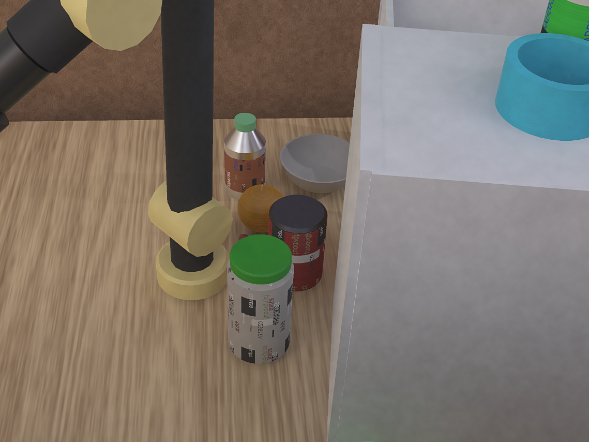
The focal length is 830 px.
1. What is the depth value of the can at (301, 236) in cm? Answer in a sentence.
The can at (301, 236) has a depth from the camera of 101.6 cm.
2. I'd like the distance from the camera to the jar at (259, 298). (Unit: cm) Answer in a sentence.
The z-distance from the camera to the jar at (259, 298) is 91 cm.
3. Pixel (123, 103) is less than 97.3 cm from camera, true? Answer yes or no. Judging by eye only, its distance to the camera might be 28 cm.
No
